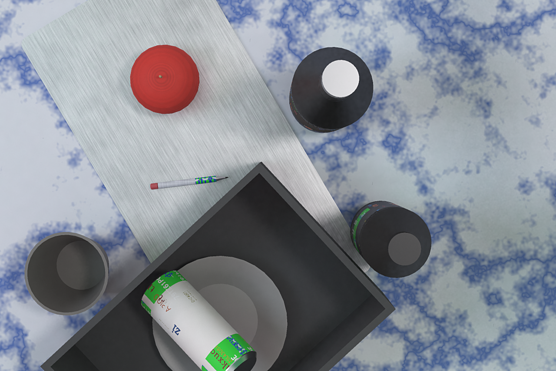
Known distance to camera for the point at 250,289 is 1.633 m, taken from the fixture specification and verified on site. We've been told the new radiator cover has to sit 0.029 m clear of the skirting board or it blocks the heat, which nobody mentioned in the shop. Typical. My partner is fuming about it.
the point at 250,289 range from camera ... 1.633 m
